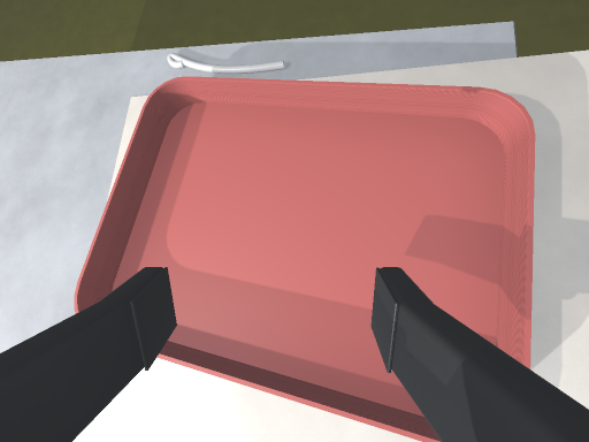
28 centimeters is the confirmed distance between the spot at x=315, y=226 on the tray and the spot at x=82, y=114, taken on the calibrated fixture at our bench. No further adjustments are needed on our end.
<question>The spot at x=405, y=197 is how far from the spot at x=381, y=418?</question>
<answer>Around 14 centimeters</answer>
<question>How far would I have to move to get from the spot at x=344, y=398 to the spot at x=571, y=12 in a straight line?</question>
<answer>Around 144 centimeters</answer>
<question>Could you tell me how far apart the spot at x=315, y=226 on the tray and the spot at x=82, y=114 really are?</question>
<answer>28 centimeters</answer>
